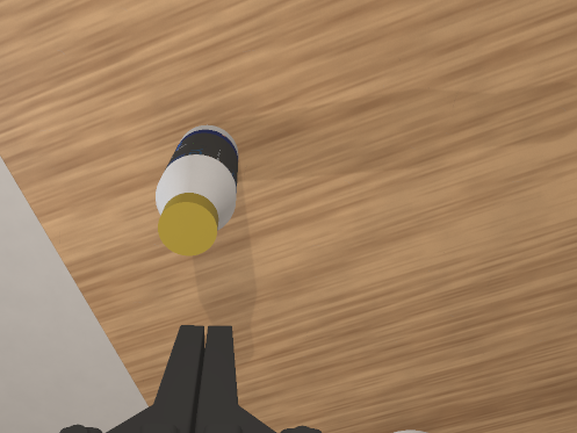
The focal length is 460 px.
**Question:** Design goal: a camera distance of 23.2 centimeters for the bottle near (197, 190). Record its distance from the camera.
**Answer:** 23.9 centimeters

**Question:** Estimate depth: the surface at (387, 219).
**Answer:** 38.6 centimeters

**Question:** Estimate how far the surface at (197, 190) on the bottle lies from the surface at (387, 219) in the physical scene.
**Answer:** 19.4 centimeters

